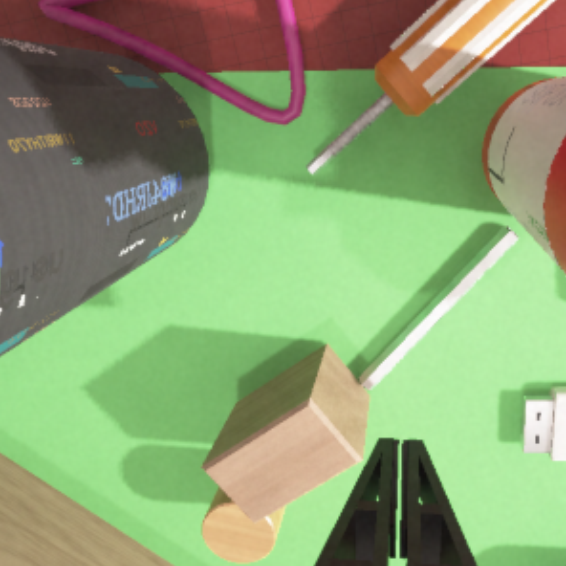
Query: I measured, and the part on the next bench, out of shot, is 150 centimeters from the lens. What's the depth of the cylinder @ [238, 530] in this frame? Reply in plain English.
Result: Maybe 21.3 centimeters.
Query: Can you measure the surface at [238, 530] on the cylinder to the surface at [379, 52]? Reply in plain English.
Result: I get 18.5 centimeters.
